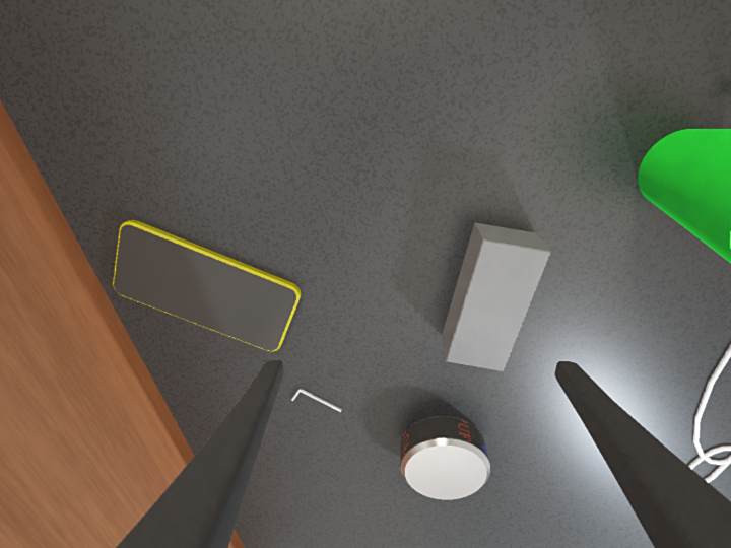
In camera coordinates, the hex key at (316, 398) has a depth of 388 millimeters.
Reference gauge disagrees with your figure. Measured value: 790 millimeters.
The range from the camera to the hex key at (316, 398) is 790 millimeters.
